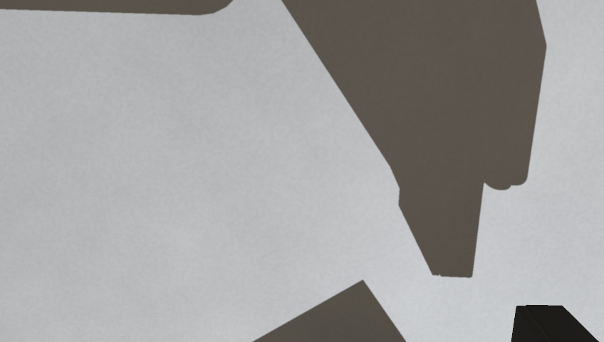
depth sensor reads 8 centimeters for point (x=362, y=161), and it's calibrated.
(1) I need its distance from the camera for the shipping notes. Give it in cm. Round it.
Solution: 8
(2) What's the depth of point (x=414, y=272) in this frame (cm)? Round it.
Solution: 9
